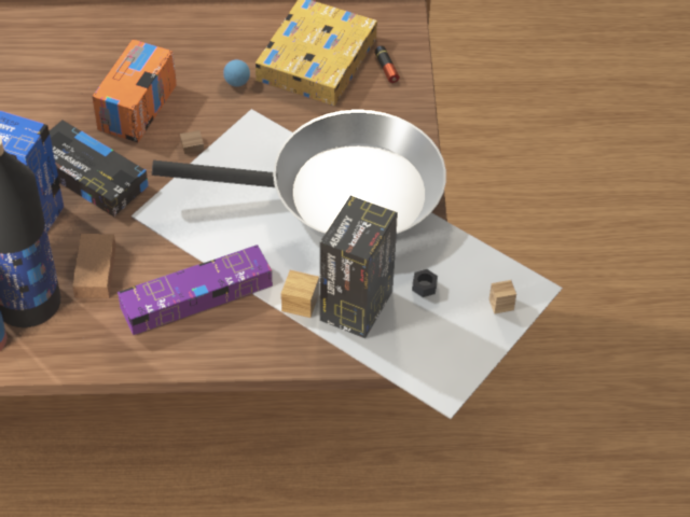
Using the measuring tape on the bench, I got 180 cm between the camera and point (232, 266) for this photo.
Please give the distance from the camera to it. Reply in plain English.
You said it's 180 cm.
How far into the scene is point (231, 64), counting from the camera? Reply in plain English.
The depth is 201 cm.
